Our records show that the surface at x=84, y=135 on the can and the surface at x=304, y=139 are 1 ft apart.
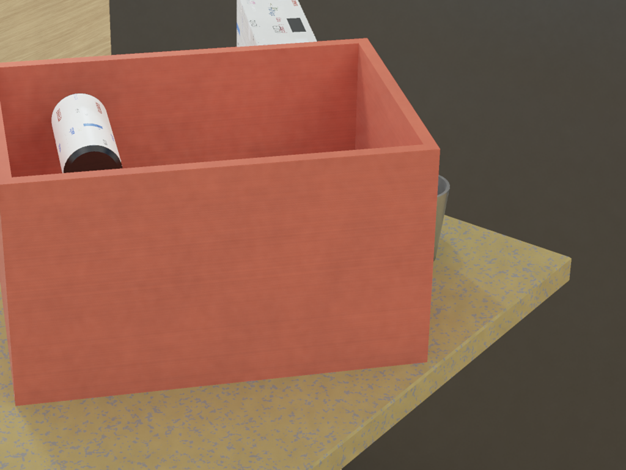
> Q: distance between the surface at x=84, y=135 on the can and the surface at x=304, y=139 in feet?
1
